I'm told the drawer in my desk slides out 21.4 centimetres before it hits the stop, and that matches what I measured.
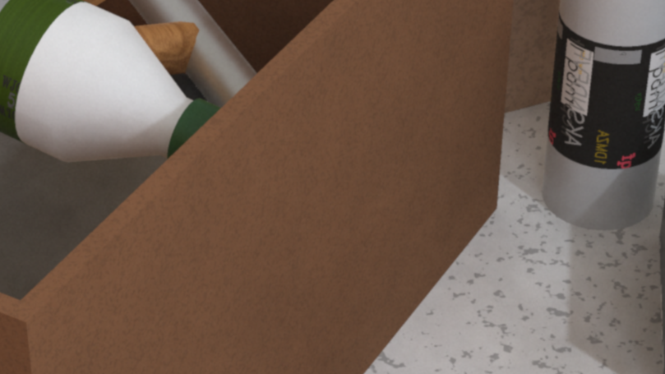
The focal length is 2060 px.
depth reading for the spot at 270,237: 84.3 centimetres
